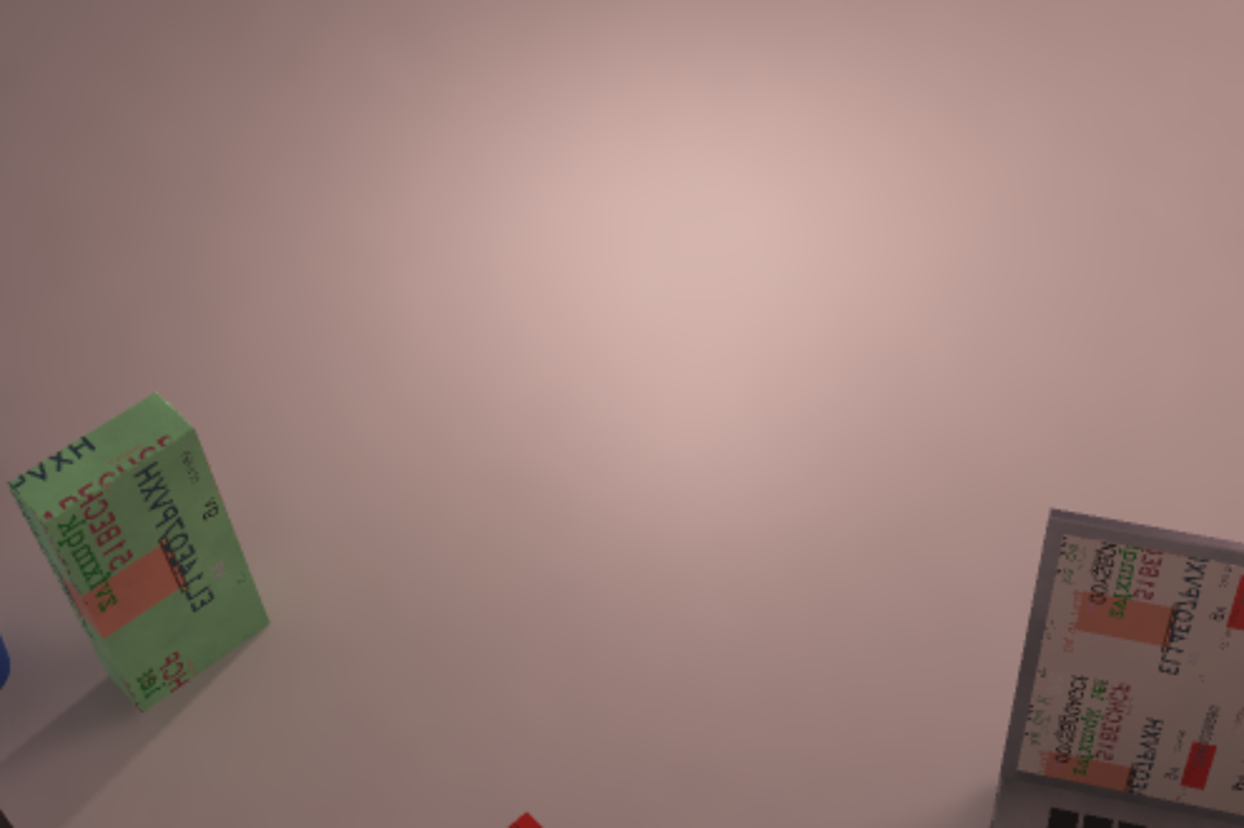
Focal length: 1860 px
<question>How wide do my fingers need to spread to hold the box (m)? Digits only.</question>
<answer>0.092</answer>
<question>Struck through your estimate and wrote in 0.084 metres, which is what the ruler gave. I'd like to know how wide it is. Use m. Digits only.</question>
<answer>0.084</answer>
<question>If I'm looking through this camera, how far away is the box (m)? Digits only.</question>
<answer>0.913</answer>
